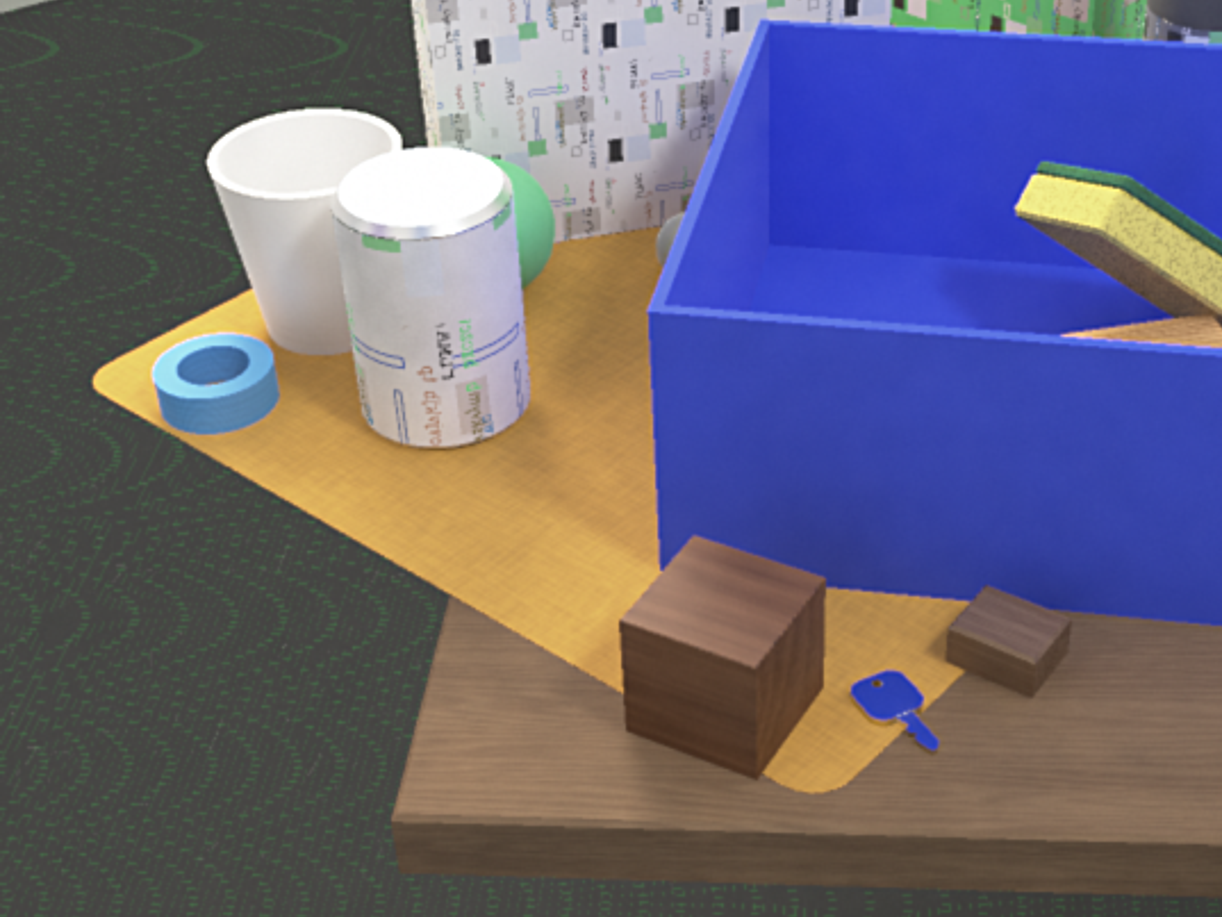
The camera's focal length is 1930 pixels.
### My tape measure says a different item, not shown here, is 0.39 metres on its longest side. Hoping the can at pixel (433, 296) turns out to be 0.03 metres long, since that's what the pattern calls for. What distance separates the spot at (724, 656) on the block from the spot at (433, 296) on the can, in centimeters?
around 22.4 centimeters

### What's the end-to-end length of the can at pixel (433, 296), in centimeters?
around 12.5 centimeters

